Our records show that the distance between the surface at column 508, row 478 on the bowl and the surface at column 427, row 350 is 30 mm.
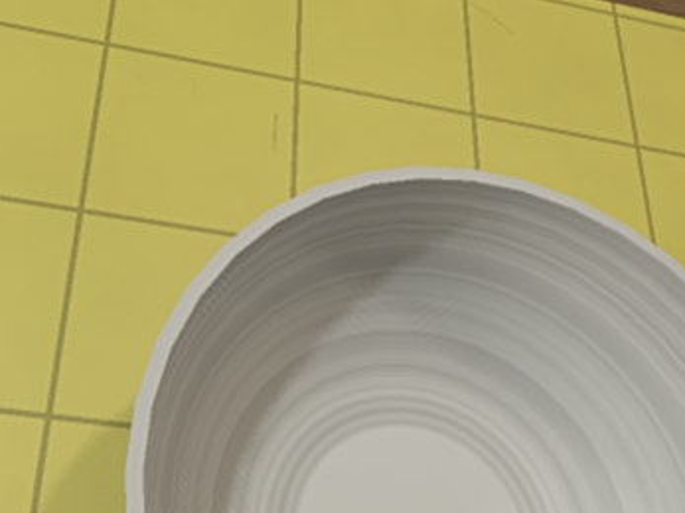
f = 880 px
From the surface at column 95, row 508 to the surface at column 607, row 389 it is 100 mm.
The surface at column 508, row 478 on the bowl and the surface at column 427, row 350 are 30 mm apart.
